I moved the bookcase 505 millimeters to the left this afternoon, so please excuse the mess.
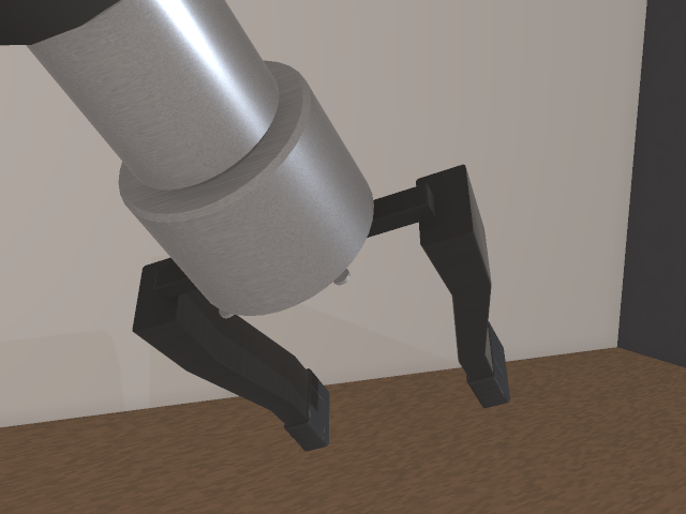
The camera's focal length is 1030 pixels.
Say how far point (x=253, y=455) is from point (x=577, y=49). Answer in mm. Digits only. 2396
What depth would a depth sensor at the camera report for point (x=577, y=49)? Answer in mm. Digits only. 4566
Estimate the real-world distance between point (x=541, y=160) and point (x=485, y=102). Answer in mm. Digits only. 419
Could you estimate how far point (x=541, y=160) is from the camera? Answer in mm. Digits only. 4557
